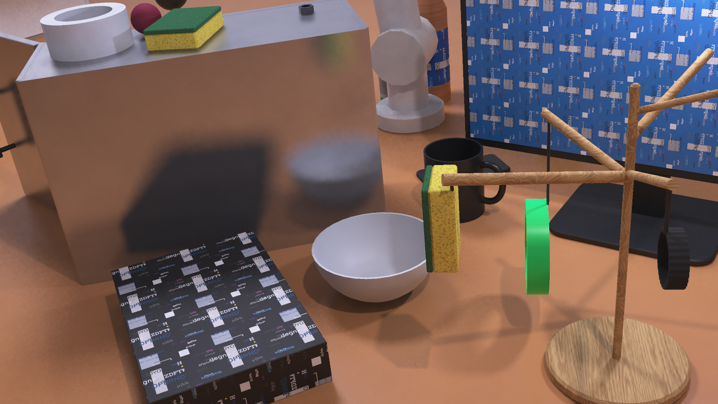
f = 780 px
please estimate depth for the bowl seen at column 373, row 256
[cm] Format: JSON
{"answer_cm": 106.8}
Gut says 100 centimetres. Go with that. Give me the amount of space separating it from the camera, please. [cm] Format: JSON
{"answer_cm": 106.8}
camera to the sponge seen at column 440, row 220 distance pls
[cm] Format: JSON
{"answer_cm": 73.1}
